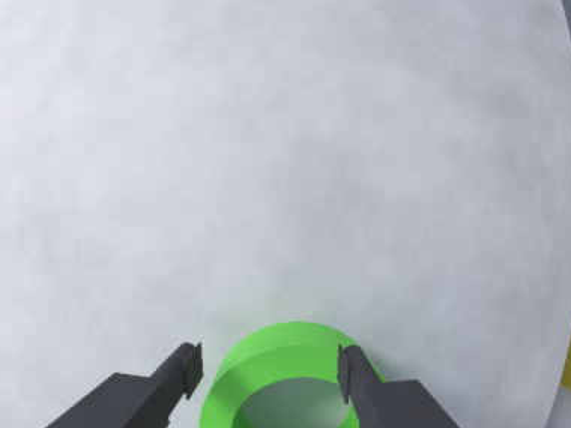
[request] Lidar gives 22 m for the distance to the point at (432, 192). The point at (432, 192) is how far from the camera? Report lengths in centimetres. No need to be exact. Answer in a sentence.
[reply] Roughly 22 centimetres. The 22 m figure must have the wrong number or unit.
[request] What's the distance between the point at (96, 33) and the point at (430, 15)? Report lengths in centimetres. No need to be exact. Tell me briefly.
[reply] Somewhere around 26 centimetres.
